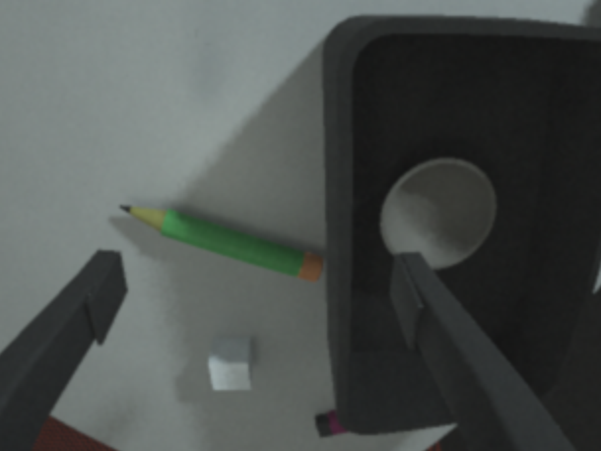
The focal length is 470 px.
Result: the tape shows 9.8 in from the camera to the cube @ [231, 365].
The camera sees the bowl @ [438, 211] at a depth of 9 in.
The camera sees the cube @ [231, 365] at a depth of 9.8 in.
